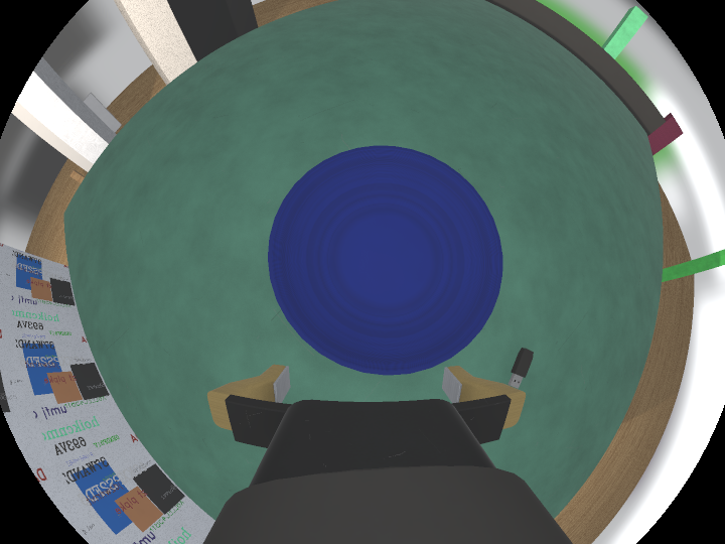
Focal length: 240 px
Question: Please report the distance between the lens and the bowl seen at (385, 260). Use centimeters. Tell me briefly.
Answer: Somewhere near 19.8 centimeters.

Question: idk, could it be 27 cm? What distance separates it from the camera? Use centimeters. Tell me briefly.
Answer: About 19.8 centimeters.

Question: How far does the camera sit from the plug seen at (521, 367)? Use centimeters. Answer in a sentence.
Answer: It's 17.6 centimeters away.

